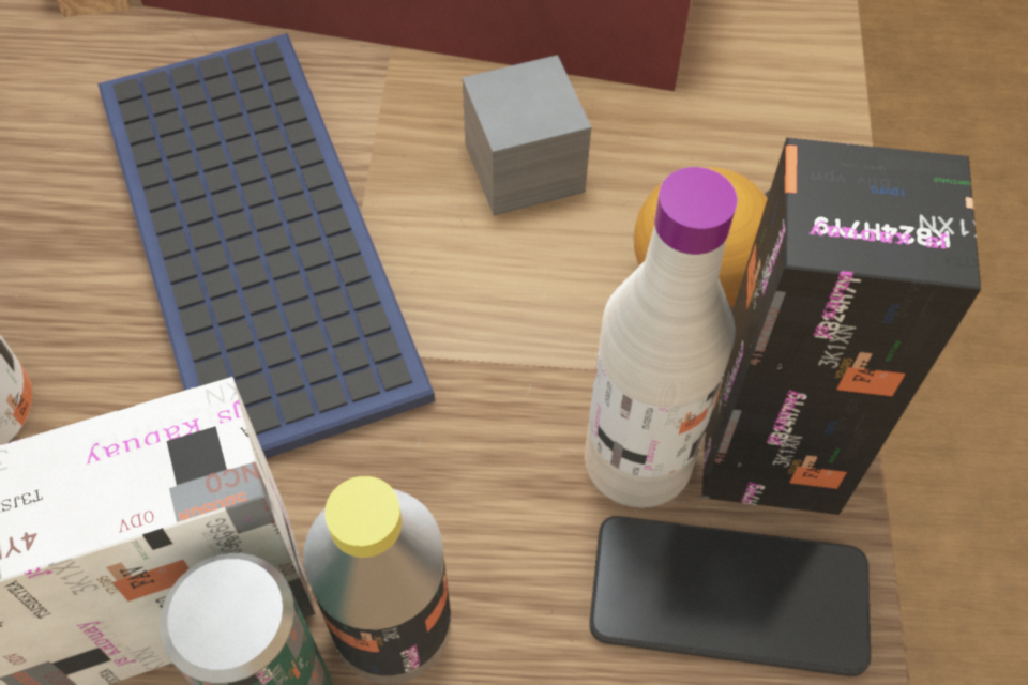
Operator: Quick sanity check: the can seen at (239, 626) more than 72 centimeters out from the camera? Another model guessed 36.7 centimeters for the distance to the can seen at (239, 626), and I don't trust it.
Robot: no
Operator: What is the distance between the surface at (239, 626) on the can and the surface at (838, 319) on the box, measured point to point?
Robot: 26.8 centimeters
